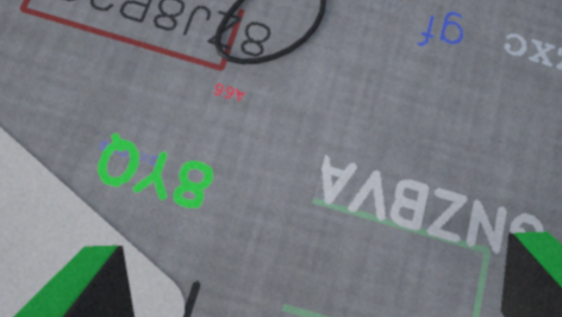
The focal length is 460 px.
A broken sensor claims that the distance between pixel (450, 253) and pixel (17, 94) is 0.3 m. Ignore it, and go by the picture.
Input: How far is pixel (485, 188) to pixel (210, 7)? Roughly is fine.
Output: 0.17 m
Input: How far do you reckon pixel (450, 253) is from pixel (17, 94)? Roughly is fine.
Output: 0.23 m
